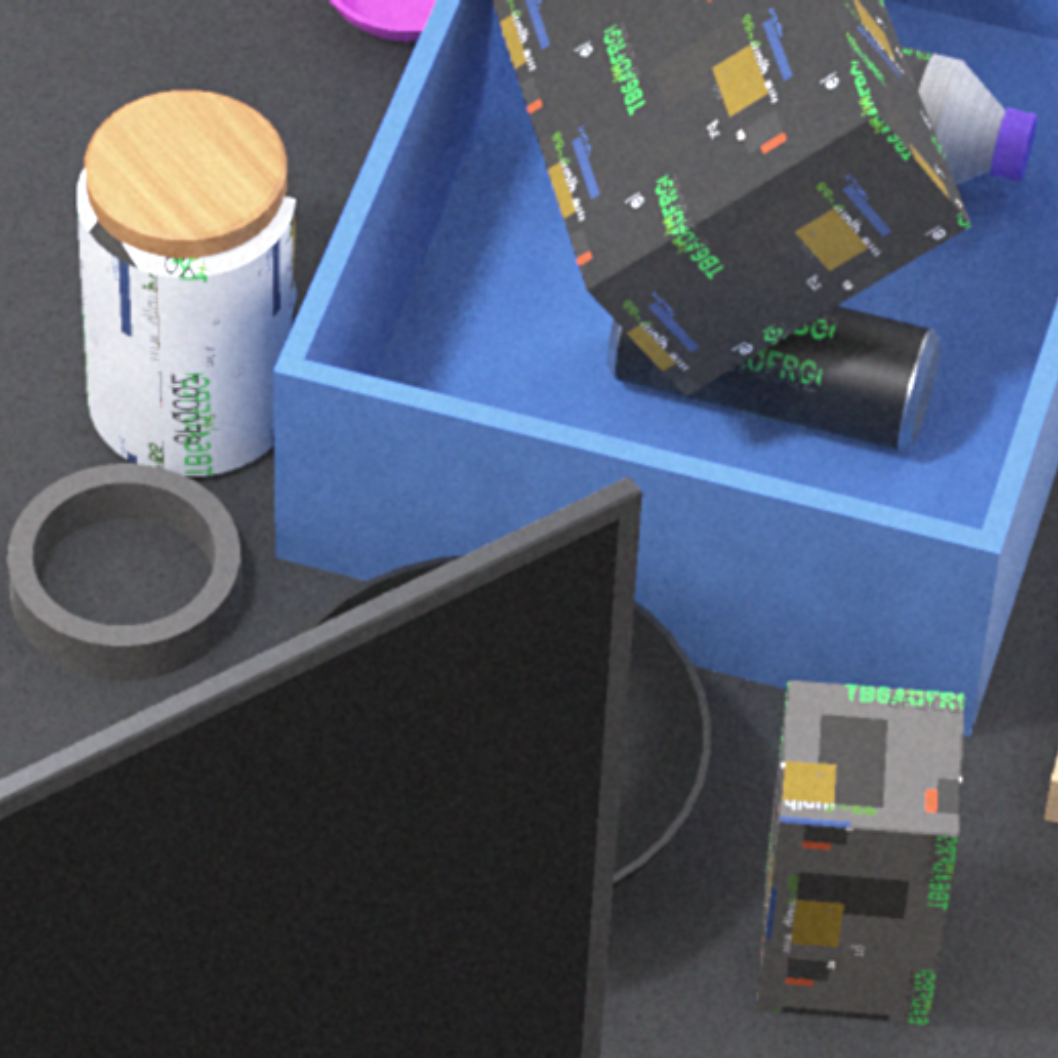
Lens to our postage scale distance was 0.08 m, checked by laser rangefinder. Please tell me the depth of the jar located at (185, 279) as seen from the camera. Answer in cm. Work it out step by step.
Physical size ≈ 16.6 cm
Endpoints: (186, 91), (186, 474)
Apparent size = 474 - 91 = 383 px
Focal length ≈ 5450 px
Distance = focal length × physical size / apparent size = 5450 × 16.6 / 383 = 236.2 cm
